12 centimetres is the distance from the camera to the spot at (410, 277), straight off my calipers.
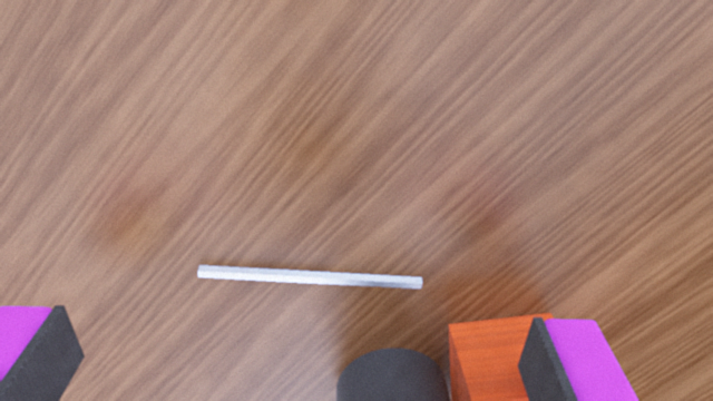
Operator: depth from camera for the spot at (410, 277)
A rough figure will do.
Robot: The depth is 12 centimetres.
